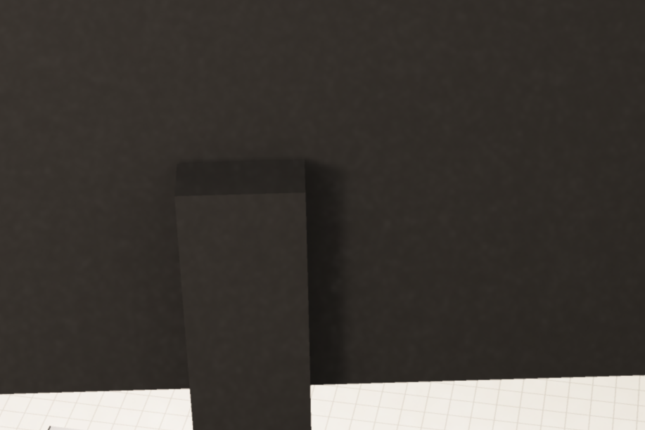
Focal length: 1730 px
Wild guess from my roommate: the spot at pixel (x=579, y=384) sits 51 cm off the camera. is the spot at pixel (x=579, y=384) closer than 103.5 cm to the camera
nope
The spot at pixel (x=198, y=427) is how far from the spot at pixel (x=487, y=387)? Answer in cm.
146.6
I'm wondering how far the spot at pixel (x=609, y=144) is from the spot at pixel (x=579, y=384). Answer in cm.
152.6
